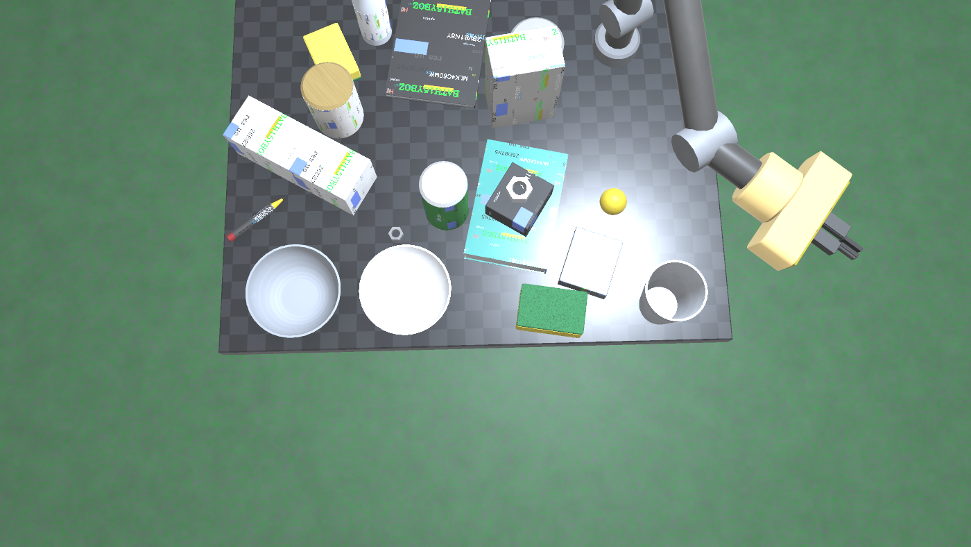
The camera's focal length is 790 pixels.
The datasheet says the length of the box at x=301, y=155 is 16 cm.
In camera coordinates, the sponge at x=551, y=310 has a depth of 81.9 cm.
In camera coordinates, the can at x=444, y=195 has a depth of 78.3 cm.
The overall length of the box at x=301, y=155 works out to 16 cm.
